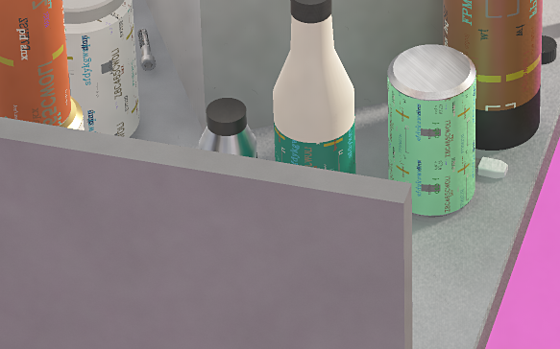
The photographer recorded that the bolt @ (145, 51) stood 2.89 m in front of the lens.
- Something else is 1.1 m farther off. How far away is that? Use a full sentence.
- That would be 3.99 m.
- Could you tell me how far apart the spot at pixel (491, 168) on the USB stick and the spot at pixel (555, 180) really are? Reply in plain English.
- Straight-line distance, the spot at pixel (491, 168) on the USB stick to the spot at pixel (555, 180): 1.41 m.
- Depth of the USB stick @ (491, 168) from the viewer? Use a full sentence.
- In camera coordinates, the USB stick @ (491, 168) has a depth of 2.77 m.
